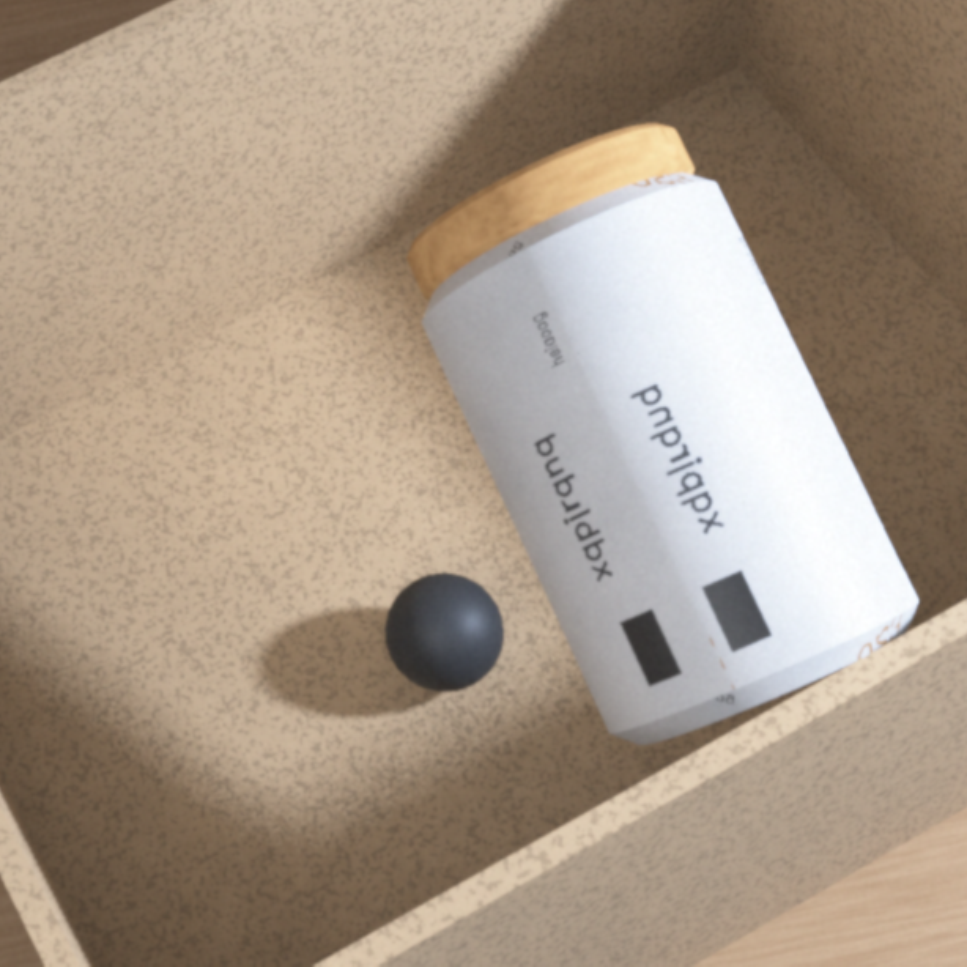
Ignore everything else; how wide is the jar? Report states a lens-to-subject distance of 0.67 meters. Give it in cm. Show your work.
Distance from the camera = 67.0 cm (from the question)
Opposite edges: (503, 500), (802, 362)
Size in the image = sqrt((802 - 503)**2 + (500 - 362)**2) = 329 px
Focal length ~ 2070 px
True size = distance from the camera * size in the image / focal length = 67.0 * 329 / 2070 = 10.6 cm
